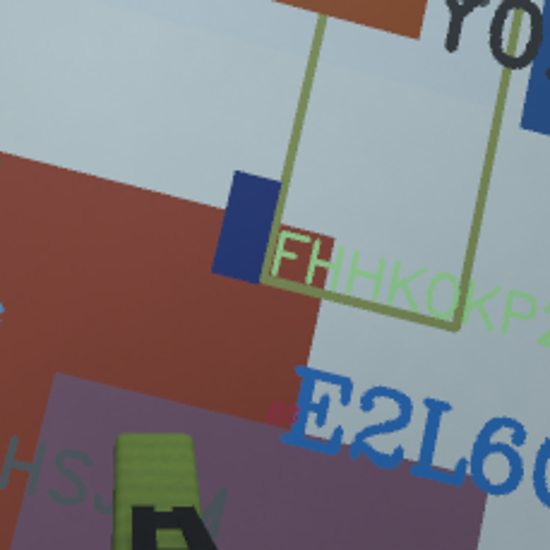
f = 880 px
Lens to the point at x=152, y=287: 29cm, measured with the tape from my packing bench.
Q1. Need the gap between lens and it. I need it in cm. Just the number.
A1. 29

